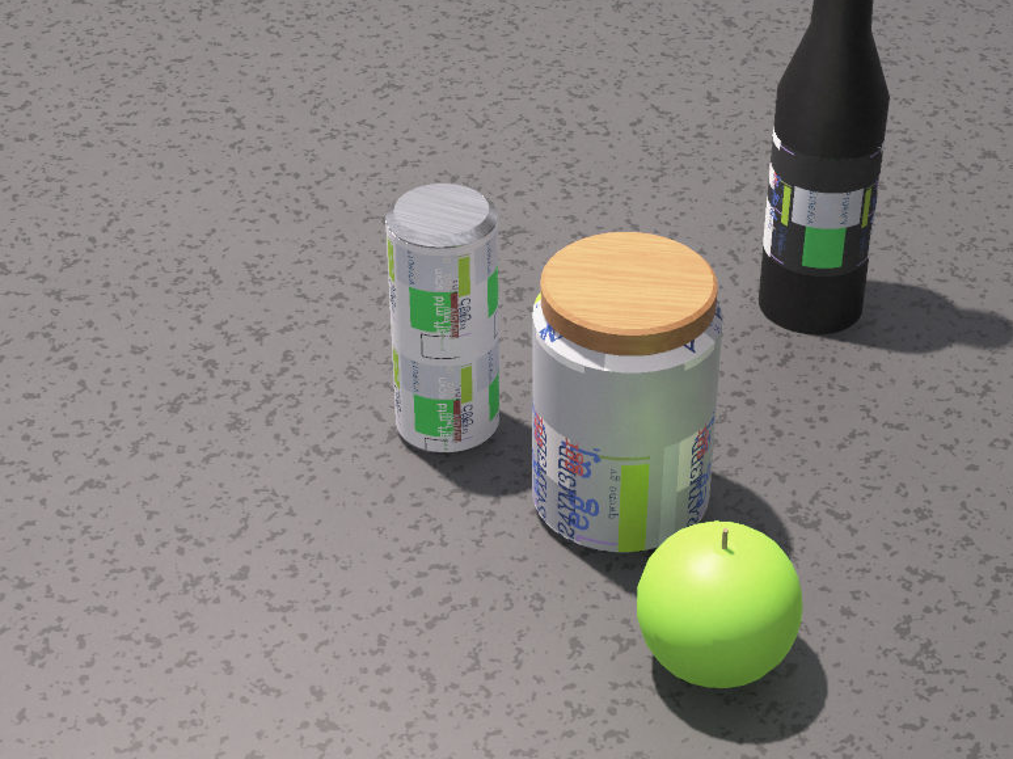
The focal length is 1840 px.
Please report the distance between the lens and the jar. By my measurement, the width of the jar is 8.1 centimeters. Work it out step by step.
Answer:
Real size ≈ 8.1 cm (your figure)
Opposite edges: (532, 391), (716, 391)
Size in pixels = 716 - 532 = 184 px
Depth = focal length * real size / size in pixels = 1840 * 8.1 / 184 = 81.0 cm
